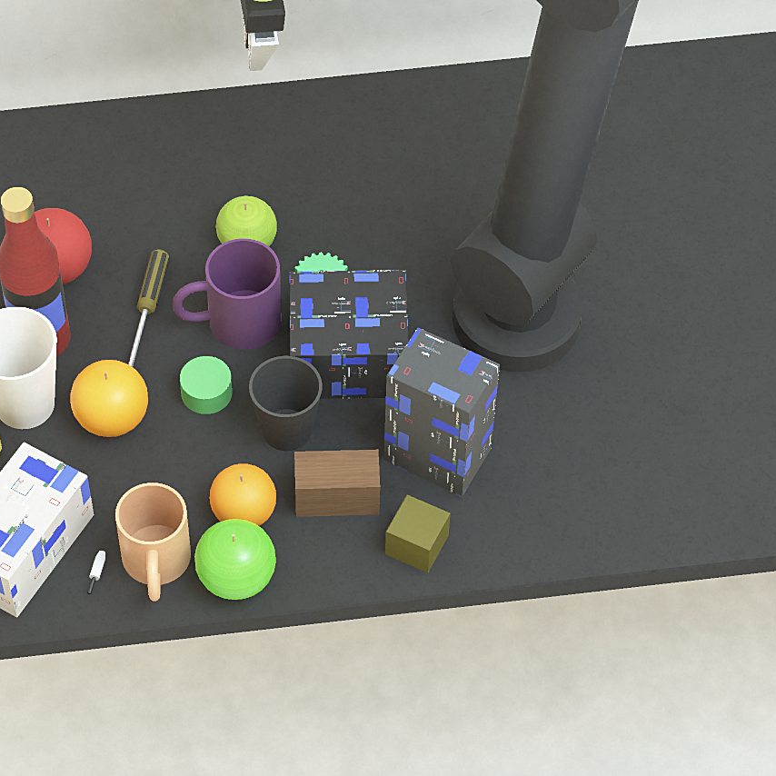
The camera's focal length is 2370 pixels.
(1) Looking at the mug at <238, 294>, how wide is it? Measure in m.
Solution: 0.09
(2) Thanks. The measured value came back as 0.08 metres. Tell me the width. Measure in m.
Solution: 0.08
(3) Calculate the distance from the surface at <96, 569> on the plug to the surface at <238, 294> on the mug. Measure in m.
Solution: 0.32
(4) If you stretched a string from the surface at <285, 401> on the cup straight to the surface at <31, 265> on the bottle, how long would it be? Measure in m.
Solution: 0.26
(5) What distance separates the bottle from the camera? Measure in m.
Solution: 2.08
